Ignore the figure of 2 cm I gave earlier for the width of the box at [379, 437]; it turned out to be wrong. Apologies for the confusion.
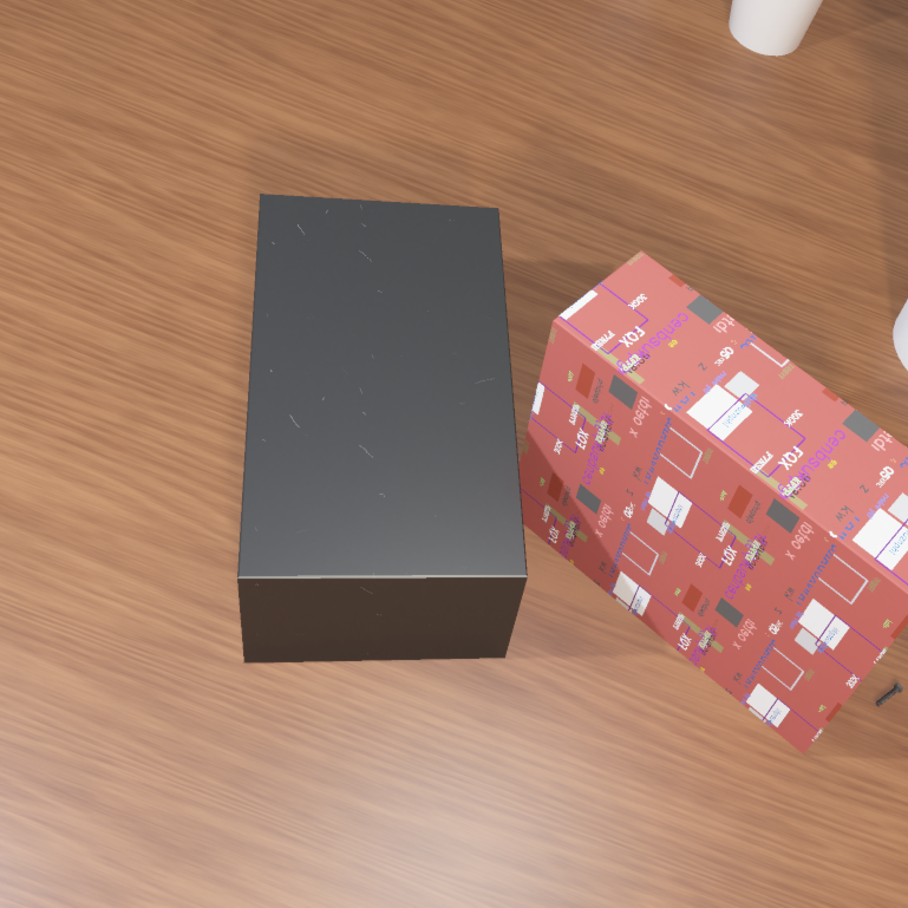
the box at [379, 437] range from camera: 63 cm
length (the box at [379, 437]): 24 cm
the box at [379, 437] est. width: 13 cm
